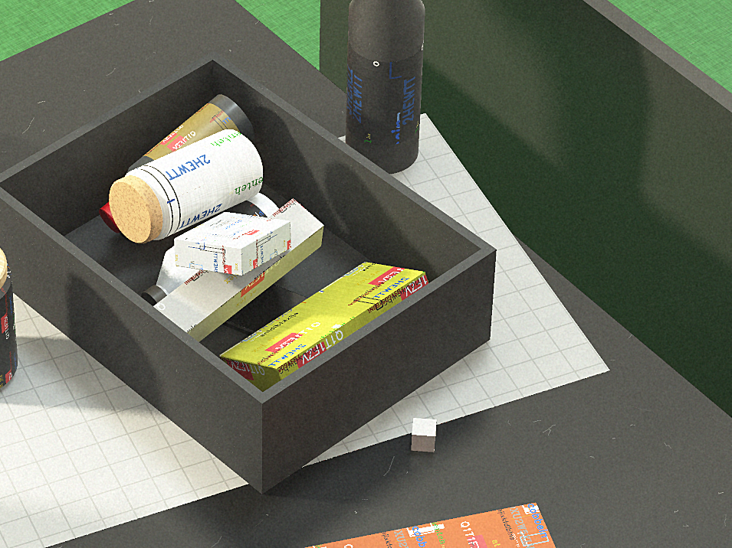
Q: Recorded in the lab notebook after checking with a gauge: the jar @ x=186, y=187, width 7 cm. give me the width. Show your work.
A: True size ≈ 7.0 cm (from the question)
No estimate is needed, so the answer is 7.0 cm.
